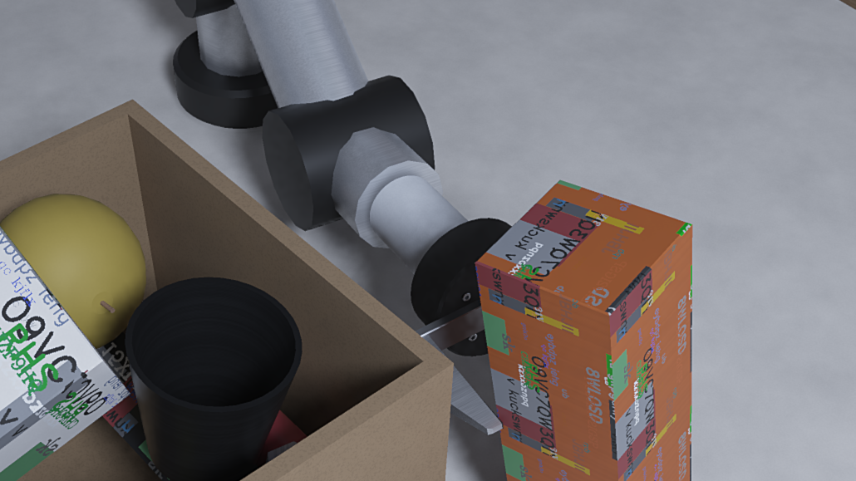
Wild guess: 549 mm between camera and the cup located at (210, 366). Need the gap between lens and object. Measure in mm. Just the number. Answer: 637
